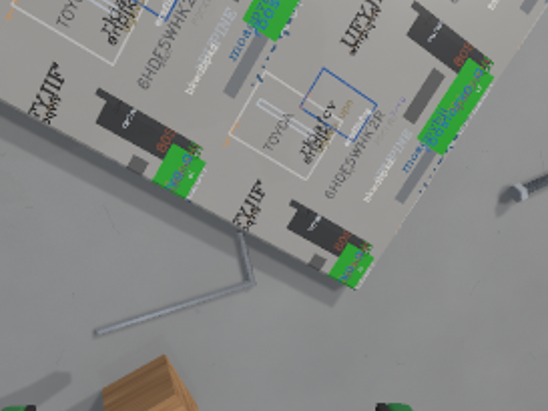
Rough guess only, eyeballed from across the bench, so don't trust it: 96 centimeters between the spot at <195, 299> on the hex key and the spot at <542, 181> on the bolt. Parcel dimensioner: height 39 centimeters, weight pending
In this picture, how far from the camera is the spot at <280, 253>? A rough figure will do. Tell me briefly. I'd say 24 centimeters.
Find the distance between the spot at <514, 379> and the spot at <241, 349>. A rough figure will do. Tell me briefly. Approximately 15 centimeters.
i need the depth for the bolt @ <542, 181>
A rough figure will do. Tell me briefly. Around 27 centimeters.
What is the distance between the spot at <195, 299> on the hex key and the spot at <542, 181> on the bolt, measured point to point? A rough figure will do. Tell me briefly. I'd say 17 centimeters.
